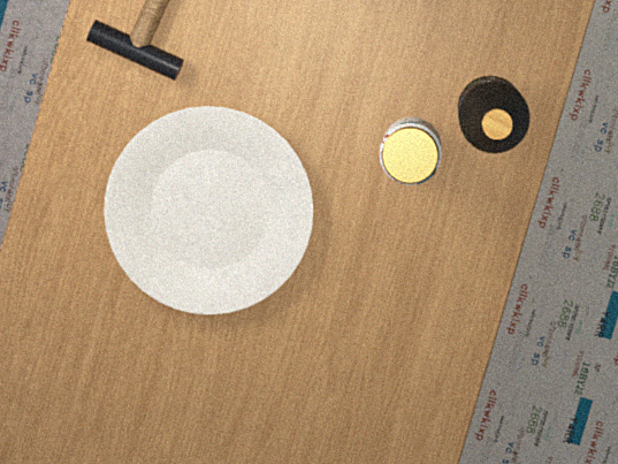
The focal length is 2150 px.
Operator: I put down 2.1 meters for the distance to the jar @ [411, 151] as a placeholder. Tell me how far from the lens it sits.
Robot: I'd estimate 2.33 meters.
